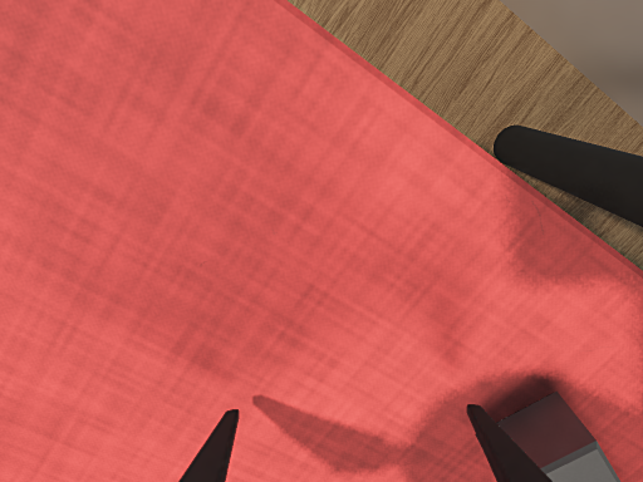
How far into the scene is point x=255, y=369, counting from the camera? 143 mm
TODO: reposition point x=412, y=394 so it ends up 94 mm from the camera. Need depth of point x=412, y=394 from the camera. 150 mm
